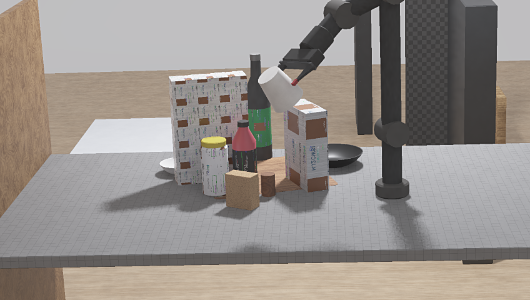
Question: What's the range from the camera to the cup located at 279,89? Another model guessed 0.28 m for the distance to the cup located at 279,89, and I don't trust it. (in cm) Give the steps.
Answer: Physical size: about 7.3 cm
Endpoints: (268, 99), (289, 78)
Size in pixels = sqrt((289 - 268)^2 + (99 - 78)^2) = 30 px
Focal length: about 1150 px
Distance = focal length * physical size / size in pixels = 1150 * 7.3 / 30 = 279.8 cm
